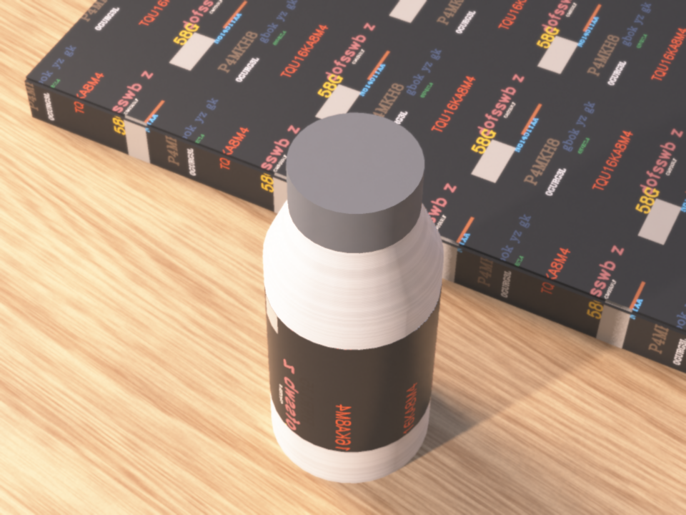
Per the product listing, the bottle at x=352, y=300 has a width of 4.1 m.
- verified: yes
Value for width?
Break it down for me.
4.1 m can't be right, so I'll go by the picture.
Distance from the camera ≈ 34.5 cm
Opposite edges: (265, 297), (440, 297)
Size in pixels = 440 - 265 = 175 px
Focal length ≈ 1480 px
Actual size = distance from the camera × size in pixels / focal length = 34.5 × 175 / 1480 = 4.1 cm
